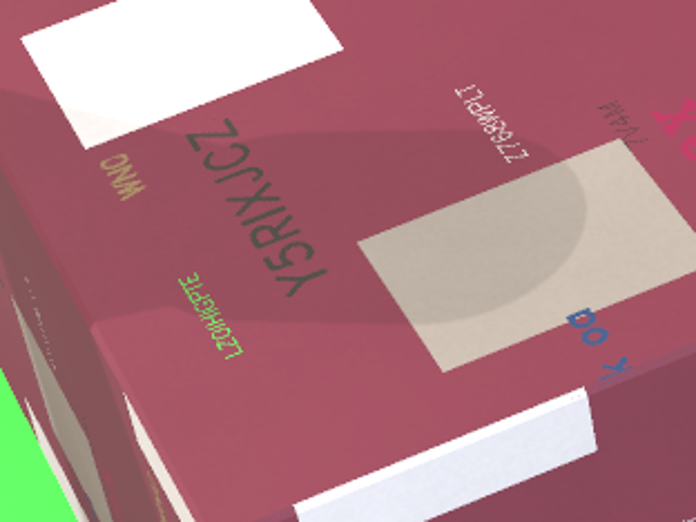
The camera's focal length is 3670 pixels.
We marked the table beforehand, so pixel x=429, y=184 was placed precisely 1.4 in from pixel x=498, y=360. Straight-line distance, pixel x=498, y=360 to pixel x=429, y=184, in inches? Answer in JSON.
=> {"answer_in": 1.4}
